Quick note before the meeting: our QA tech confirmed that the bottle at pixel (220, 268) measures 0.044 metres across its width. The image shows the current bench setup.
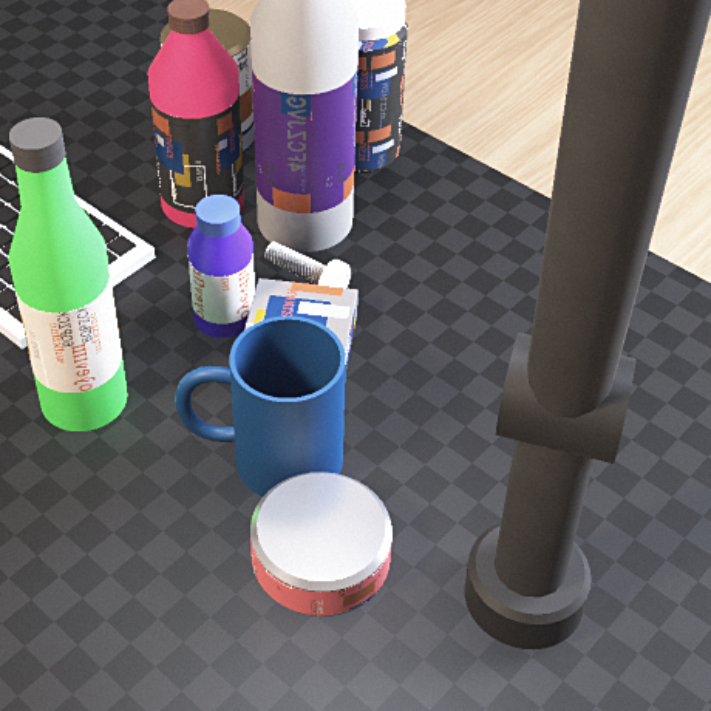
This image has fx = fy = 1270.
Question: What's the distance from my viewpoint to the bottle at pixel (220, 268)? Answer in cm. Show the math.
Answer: Physical size = 4.4 cm (given)
Endpoints: (190, 267), (253, 265)
Apparent size = sqrt((253 - 190)**2 + (267 - 265)**2) = 63 px
Distance = focal length * physical size / apparent size = 1270 * 4.4 / 63 = 88.7 cm
